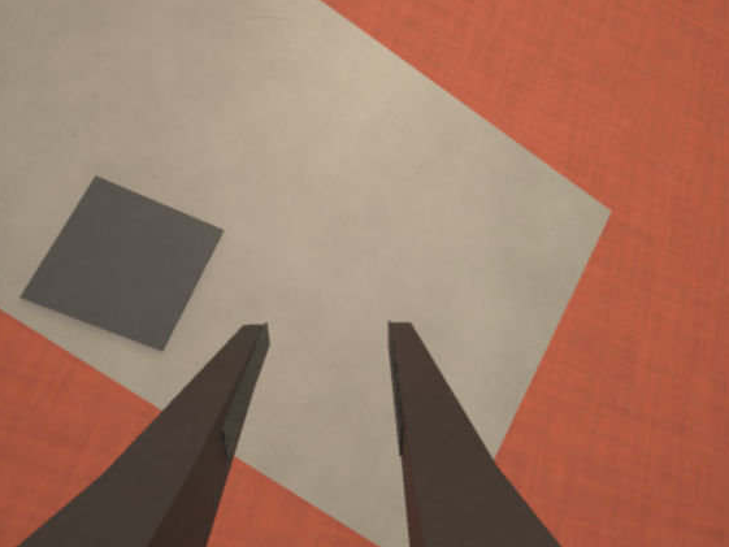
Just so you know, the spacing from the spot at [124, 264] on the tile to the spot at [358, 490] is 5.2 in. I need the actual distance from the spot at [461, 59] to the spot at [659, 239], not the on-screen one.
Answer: 5.8 in
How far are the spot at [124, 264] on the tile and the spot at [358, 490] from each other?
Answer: 5.2 in
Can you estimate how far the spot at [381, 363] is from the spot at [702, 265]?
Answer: 7.6 in
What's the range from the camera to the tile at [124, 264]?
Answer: 6.8 in
